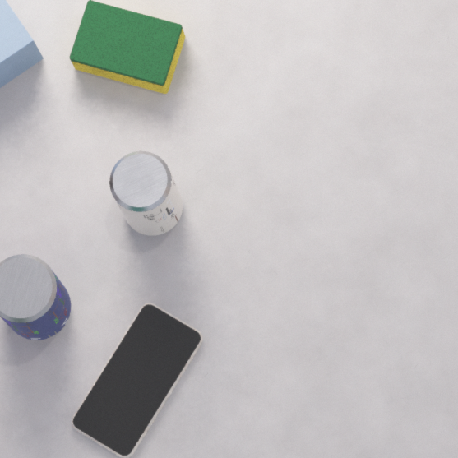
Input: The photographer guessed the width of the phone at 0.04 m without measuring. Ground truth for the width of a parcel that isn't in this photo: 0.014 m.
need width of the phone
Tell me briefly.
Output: Looks like 0.08 m.
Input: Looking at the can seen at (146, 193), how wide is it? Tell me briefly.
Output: Something like 0.06 m.
